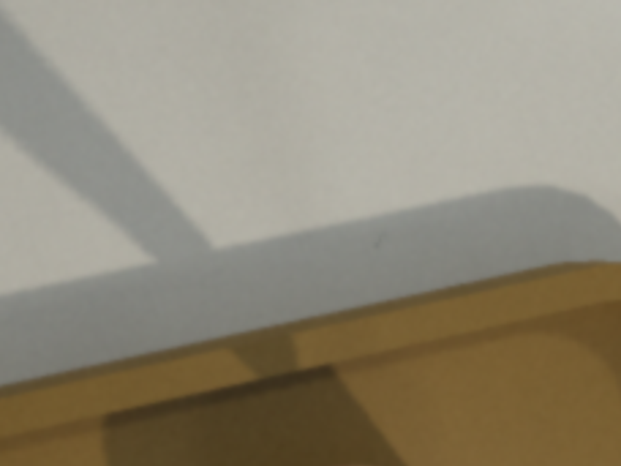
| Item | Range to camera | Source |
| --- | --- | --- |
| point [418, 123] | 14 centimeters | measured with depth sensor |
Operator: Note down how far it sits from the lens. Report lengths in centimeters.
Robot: 14 centimeters
